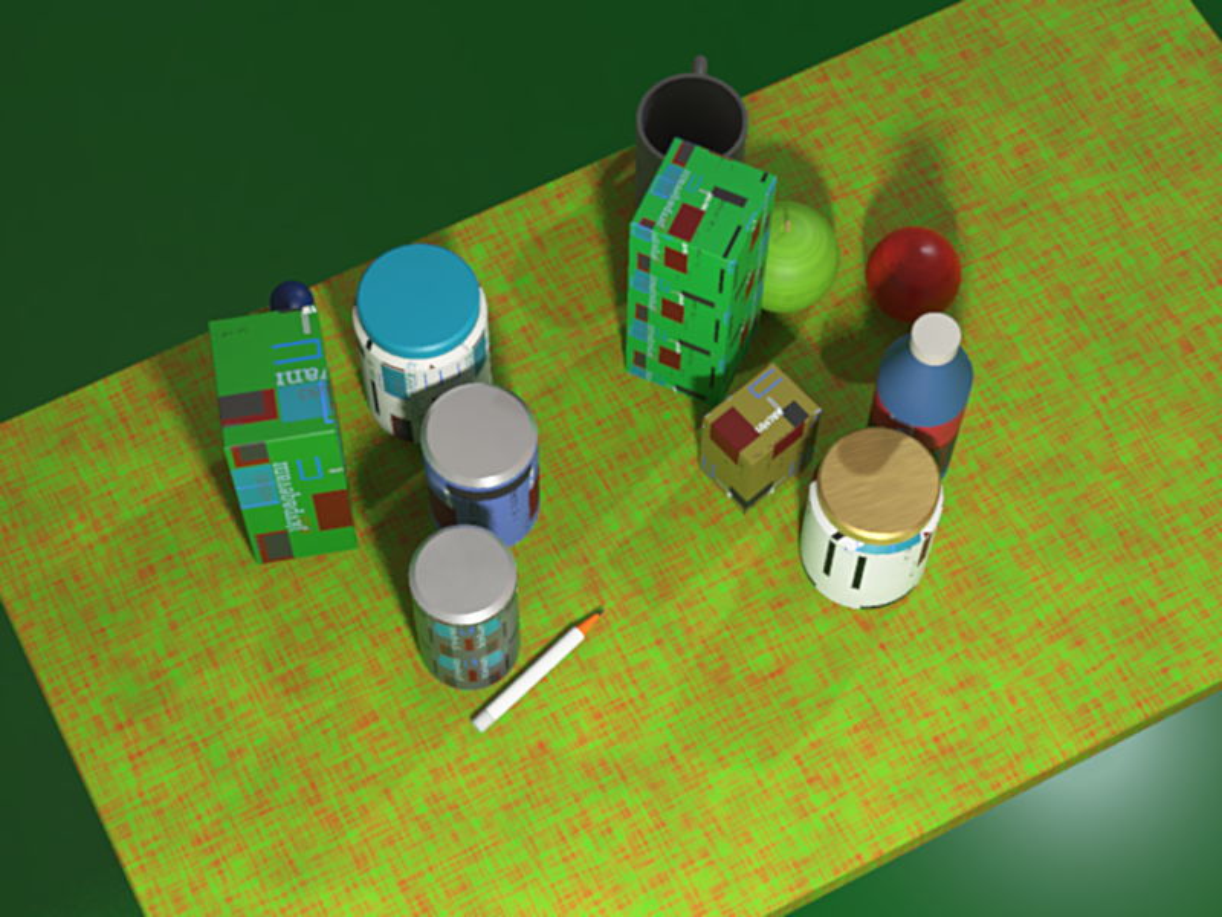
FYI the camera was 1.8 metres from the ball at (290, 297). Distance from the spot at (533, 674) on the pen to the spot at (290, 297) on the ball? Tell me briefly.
Straight line: 0.32 metres.
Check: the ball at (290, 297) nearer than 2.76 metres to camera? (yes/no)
yes
